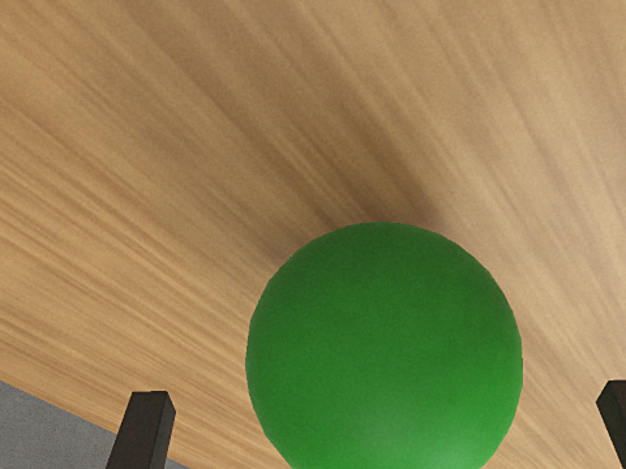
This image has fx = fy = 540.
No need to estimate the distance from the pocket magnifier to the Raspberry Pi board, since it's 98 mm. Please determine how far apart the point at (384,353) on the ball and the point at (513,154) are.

Roughly 63 mm.

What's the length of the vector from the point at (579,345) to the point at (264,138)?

About 136 mm.

